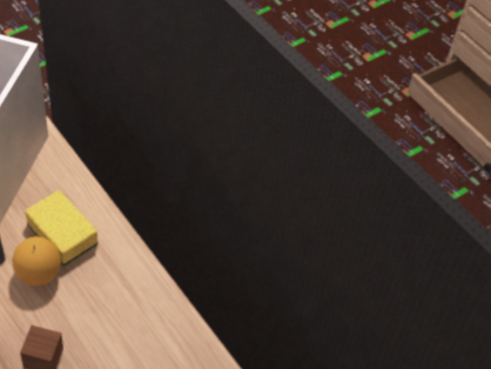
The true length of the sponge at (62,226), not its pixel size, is 0.11 meters.
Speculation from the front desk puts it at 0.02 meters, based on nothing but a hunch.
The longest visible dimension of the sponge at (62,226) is 0.11 meters.
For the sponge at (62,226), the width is 0.07 meters.
